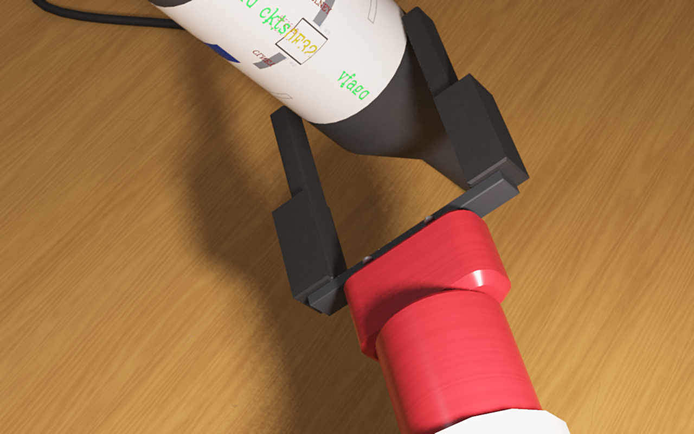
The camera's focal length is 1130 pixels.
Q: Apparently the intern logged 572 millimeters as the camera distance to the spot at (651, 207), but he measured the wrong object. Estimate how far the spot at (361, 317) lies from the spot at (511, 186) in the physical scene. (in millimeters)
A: 85 millimeters
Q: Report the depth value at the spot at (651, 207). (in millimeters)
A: 704 millimeters
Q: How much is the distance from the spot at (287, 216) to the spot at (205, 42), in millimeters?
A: 91 millimeters
